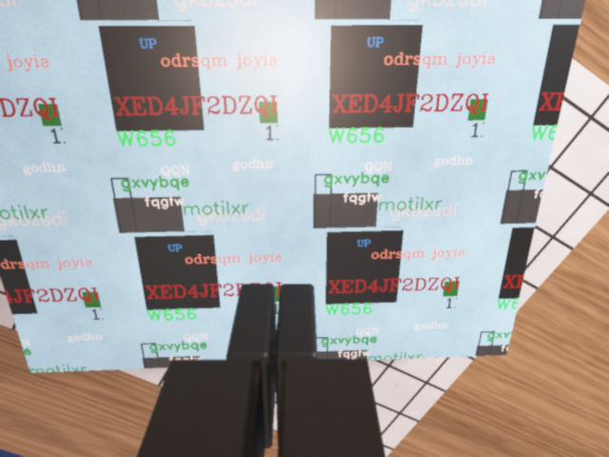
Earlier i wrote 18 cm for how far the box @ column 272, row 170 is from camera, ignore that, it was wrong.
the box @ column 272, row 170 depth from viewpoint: 21 cm
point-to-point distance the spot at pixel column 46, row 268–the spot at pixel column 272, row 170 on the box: 11.9 cm
